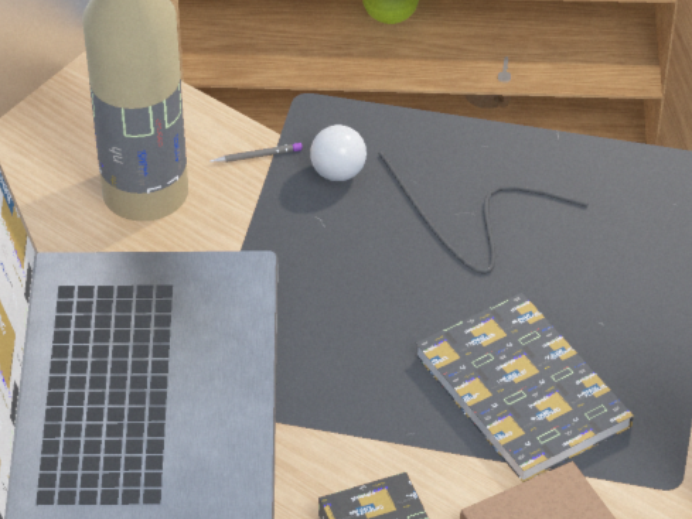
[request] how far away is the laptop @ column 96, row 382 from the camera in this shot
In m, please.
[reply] Approximately 2.1 metres
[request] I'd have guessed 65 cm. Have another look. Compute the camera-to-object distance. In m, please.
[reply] Approximately 2.1 metres
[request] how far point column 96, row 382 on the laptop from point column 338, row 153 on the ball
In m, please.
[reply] Approximately 0.35 metres
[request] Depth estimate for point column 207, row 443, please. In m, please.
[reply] Approximately 2.05 metres
